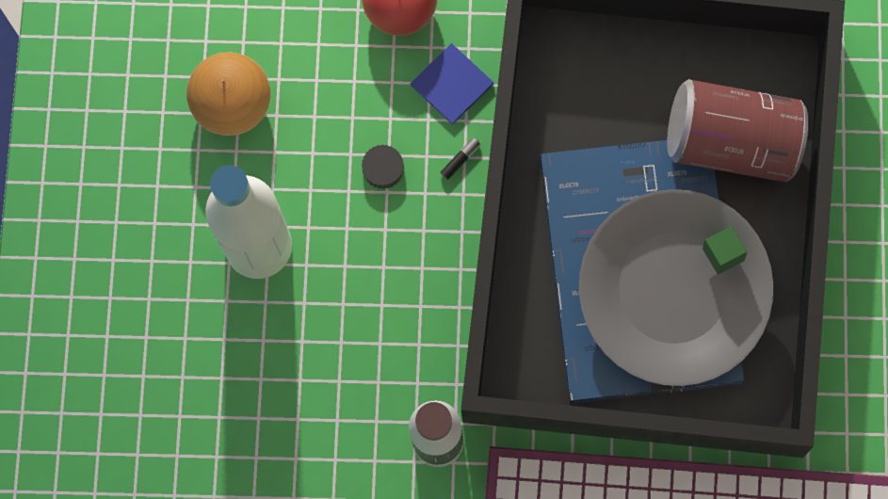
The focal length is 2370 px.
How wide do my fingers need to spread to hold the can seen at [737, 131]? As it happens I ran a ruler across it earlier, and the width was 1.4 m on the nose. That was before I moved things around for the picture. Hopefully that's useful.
It looks closer to 0.07 m, so I'd double-check that 1.4 m.

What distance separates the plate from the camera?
about 2.08 m

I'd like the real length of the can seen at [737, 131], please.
about 0.12 m

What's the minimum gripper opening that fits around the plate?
about 0.17 m

